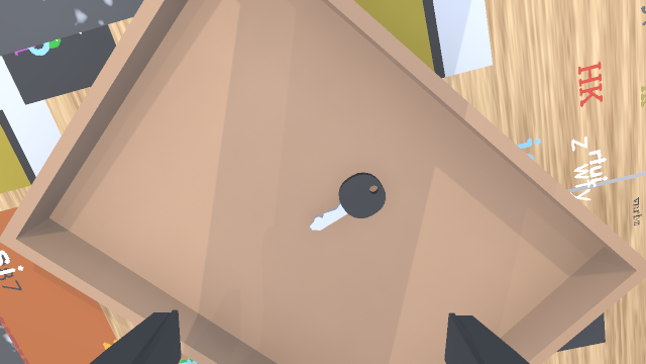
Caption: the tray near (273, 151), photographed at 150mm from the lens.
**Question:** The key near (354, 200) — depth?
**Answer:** Depth: 153mm.

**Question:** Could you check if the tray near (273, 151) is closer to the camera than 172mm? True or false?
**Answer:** true

